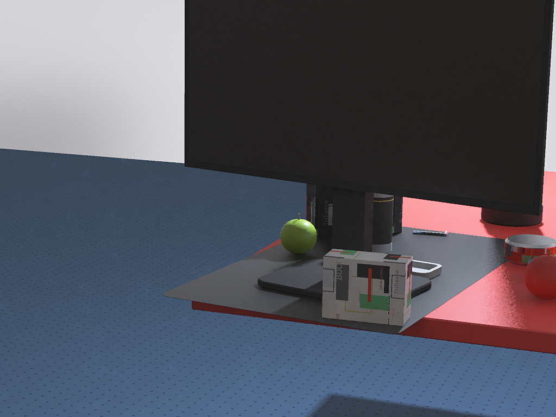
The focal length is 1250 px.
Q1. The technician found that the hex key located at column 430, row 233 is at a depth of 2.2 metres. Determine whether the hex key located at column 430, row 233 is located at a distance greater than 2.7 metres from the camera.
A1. No

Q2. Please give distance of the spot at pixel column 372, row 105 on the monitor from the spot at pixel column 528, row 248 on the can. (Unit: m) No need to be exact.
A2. Approximately 0.4 metres

